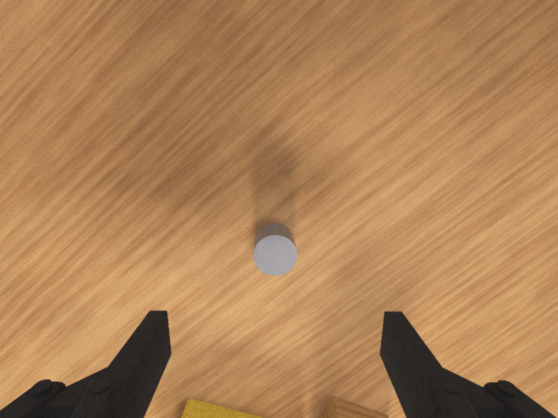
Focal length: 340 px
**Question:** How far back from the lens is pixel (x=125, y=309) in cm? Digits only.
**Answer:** 27.9

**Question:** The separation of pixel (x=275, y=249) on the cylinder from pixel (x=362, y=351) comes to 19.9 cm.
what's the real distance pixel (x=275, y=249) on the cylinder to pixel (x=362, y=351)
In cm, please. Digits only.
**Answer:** 19.9

